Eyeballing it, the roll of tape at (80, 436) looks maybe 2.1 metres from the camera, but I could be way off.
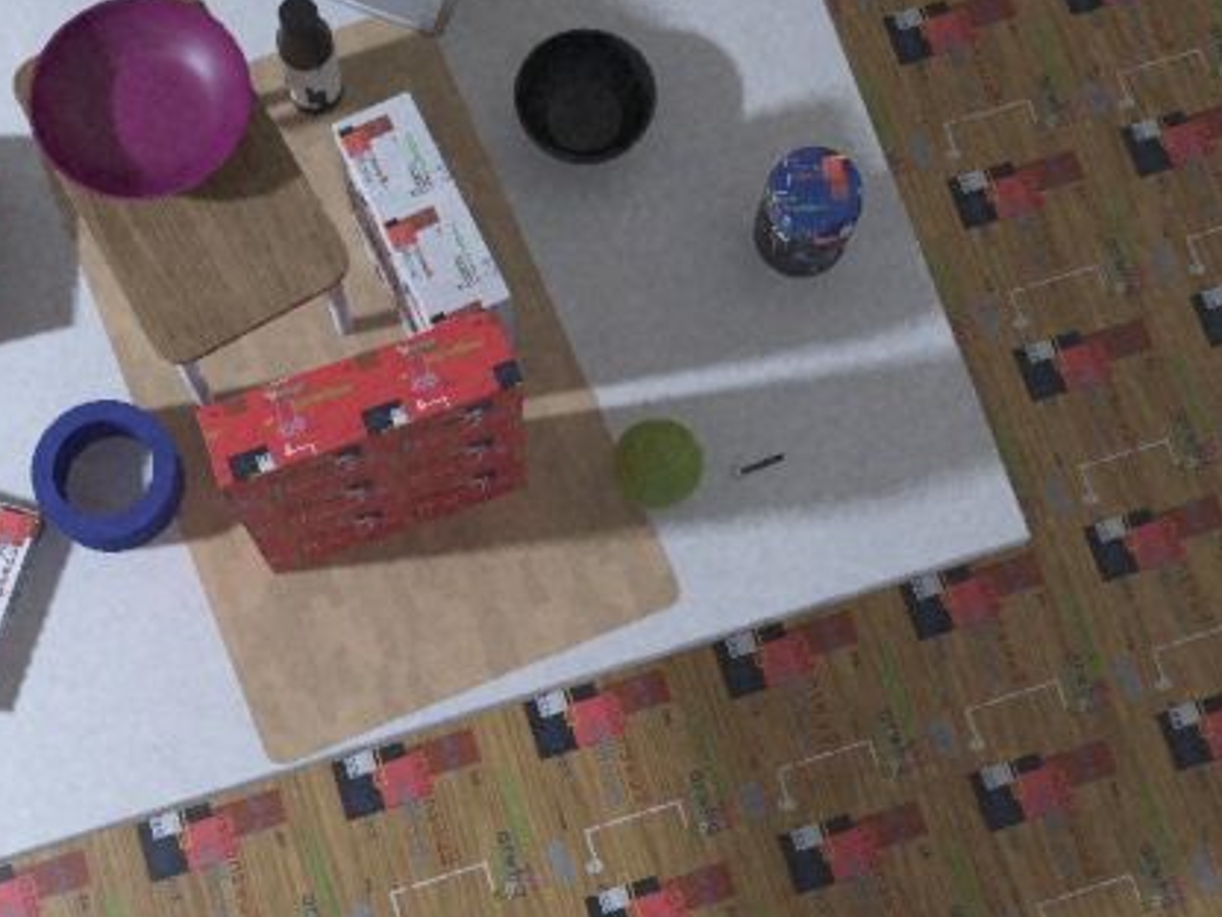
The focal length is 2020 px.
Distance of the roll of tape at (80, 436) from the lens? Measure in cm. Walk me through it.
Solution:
True span ≈ 11.6 cm
Opposite edges: (55, 421), (163, 529)
Span in pixels = √((163 − 55)² + (529 − 421)²) = 153 px
Depth = focal length × true span ÷ span in pixels = 2020 × 11.6 ÷ 153 = 153.2 cm
